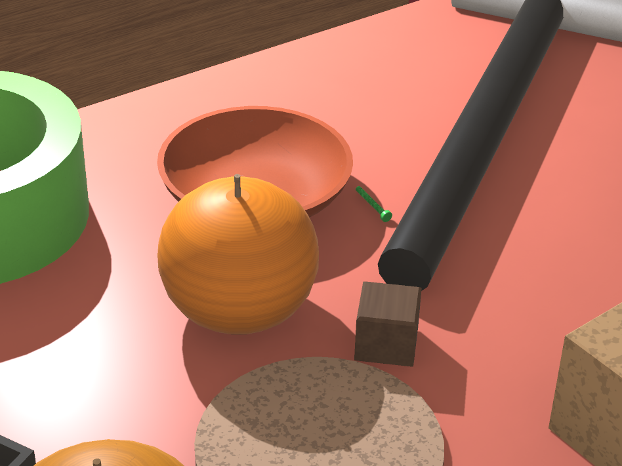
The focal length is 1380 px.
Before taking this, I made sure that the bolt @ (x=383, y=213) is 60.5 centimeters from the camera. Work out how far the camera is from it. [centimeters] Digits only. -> 60.5
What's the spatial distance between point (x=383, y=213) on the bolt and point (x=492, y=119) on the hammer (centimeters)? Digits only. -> 7.4
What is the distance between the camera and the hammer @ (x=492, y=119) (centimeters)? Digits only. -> 63.5
